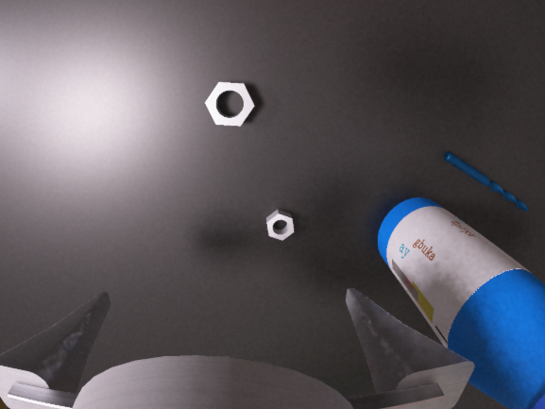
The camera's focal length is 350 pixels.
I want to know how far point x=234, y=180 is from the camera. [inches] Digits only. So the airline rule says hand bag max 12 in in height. 6.9
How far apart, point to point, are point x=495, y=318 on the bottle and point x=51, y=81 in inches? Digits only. 8.6
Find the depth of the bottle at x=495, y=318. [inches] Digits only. 3.6
